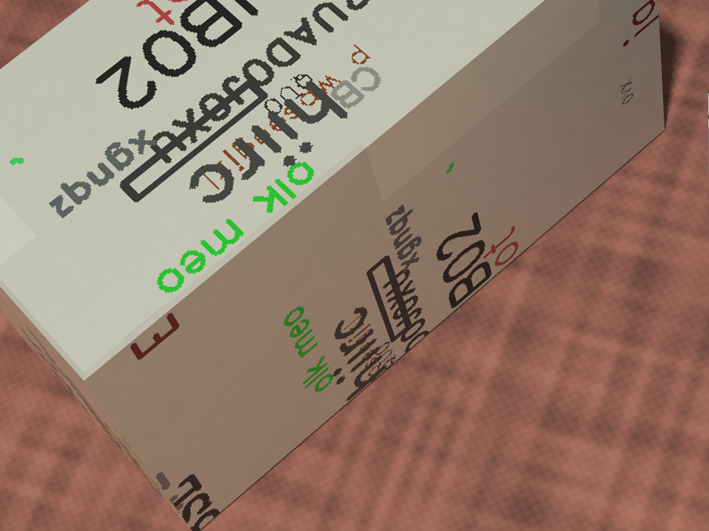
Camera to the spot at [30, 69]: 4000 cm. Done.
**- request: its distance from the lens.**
That 4000 cm doesn't fit this picture. I'd estimate 31.6 cm.

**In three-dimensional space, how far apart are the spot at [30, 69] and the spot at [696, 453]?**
14 cm

